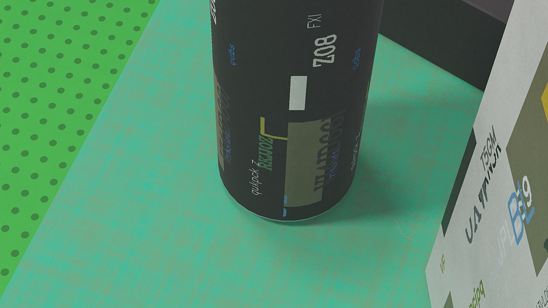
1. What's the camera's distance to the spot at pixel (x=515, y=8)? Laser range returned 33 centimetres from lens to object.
33 centimetres
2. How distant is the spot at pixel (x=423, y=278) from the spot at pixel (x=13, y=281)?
20.4 centimetres
